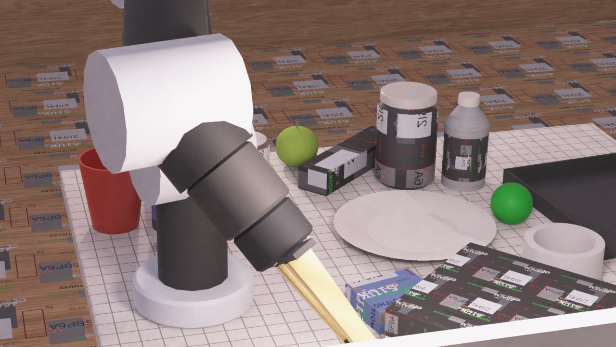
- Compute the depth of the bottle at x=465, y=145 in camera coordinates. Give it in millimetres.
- 1723 mm.
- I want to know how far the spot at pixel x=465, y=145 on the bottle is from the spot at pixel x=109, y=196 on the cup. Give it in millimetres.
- 504 mm.
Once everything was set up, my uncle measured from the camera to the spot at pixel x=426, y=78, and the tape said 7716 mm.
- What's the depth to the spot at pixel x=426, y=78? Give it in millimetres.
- 7716 mm.
